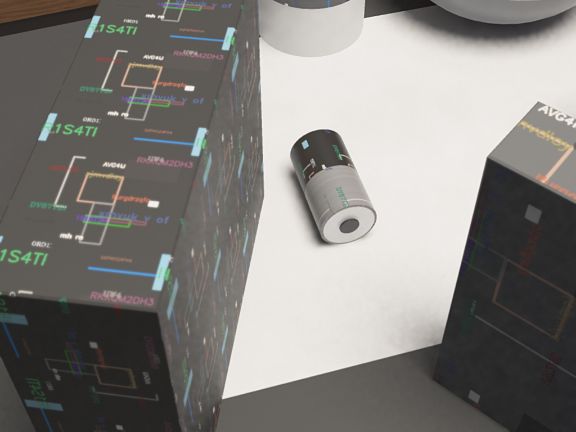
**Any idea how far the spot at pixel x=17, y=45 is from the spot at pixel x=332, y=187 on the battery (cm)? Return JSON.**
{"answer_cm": 26.9}

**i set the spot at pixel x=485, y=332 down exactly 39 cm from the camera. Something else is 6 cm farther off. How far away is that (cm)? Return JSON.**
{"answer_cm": 45}

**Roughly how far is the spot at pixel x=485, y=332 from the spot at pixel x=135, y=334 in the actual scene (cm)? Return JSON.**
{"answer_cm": 17}

